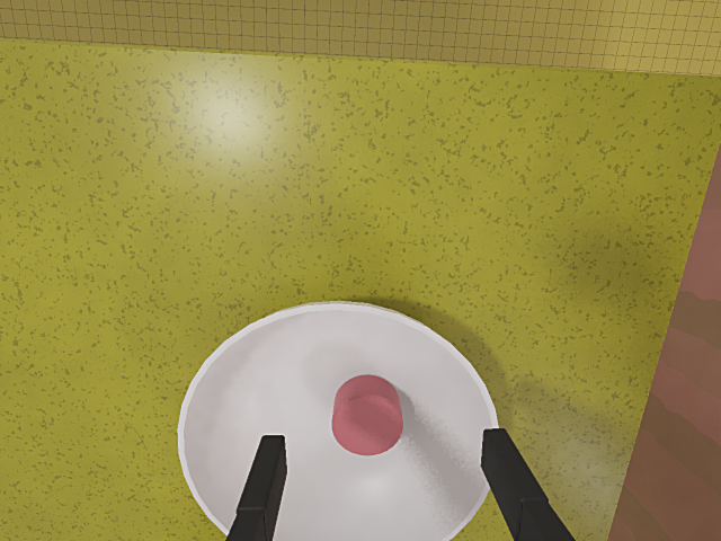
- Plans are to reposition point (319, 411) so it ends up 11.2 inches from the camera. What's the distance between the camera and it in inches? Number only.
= 9
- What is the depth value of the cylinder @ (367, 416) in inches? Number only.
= 8
